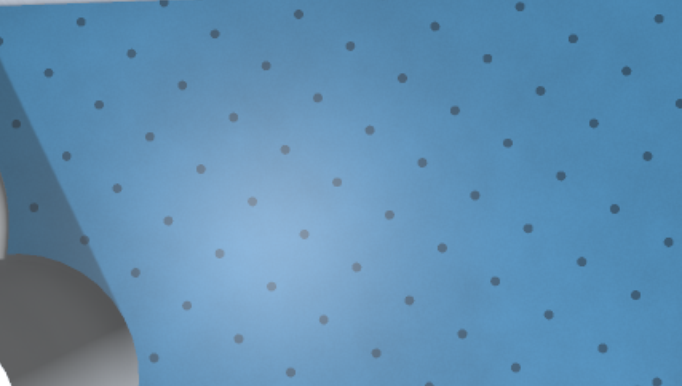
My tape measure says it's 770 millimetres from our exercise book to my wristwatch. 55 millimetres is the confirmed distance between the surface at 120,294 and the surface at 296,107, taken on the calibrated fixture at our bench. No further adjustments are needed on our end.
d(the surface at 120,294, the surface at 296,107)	55 millimetres
